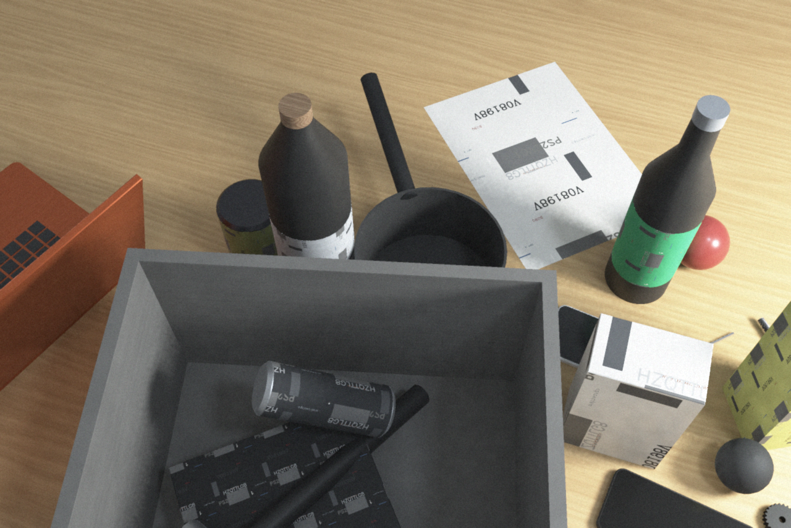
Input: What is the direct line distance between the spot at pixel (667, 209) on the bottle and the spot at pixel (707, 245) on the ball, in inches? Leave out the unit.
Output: 6.3
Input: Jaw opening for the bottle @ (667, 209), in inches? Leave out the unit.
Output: 2.9
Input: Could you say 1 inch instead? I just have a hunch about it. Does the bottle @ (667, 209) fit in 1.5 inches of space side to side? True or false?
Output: False.
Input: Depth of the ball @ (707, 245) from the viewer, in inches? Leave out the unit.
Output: 39
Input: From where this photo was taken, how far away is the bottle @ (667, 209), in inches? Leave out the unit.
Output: 33.9
